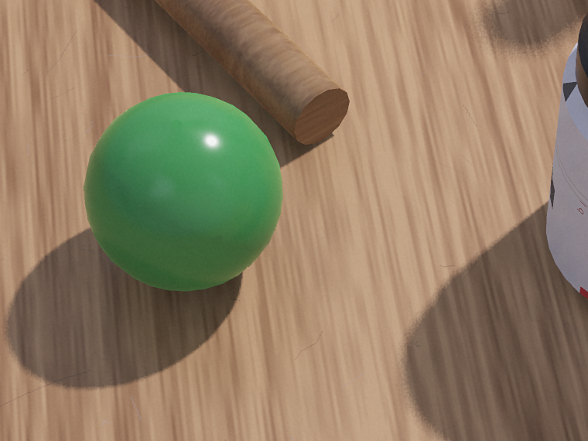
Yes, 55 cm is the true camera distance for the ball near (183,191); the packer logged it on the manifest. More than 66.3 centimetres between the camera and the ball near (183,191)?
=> No.
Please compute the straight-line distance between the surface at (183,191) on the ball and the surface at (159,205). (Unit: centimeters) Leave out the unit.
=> 0.8
